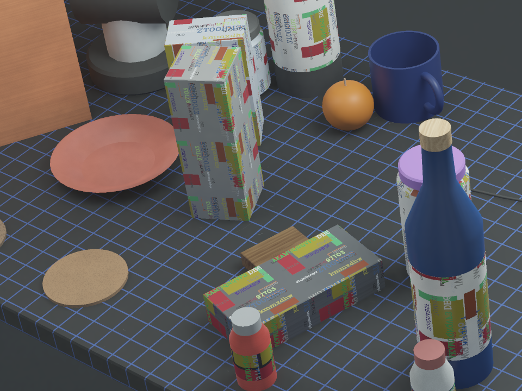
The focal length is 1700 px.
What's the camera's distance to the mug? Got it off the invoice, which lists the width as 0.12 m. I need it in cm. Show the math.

Real size = 12.0 cm (your figure)
Edge pixels: (371, 80), (441, 73)
Size in the image = √((441 − 371)² + (80 − 73)²) = 70 px
Distance = focal length × real size ÷ size in the image = 1700 × 12.0 ÷ 70 = 291.4 cm
